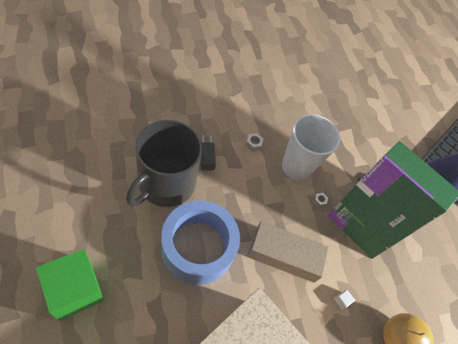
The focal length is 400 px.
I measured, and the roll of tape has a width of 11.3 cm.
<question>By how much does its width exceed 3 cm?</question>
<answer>Going by the figure you gave, it's 8.3 cm.</answer>
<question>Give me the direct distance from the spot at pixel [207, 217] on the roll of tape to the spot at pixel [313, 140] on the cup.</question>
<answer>I get 23.4 cm.</answer>
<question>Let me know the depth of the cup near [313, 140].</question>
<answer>69.5 cm.</answer>
